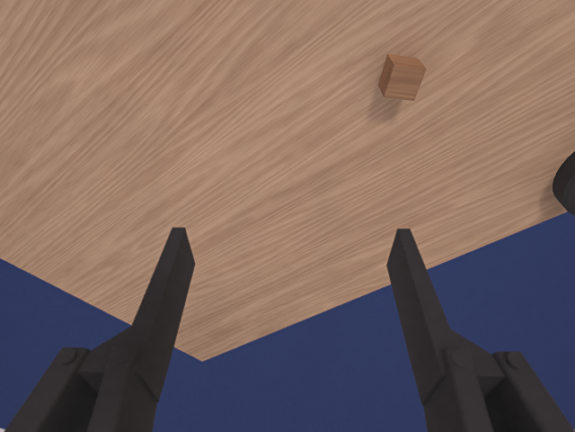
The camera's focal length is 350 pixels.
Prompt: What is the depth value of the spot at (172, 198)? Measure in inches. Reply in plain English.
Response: The camera sees the spot at (172, 198) at a depth of 13.7 in.

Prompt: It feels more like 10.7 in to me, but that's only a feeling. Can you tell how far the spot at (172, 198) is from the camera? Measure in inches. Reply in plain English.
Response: Along the camera's viewing axis, the spot at (172, 198) is 13.7 in out.

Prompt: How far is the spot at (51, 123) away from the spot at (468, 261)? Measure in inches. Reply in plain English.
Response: Between the spot at (51, 123) and the spot at (468, 261), the distance is 70.1 in.

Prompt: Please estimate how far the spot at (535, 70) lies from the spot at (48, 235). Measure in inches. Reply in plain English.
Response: The segment joining the spot at (535, 70) and the spot at (48, 235) has a length of 18.8 in.

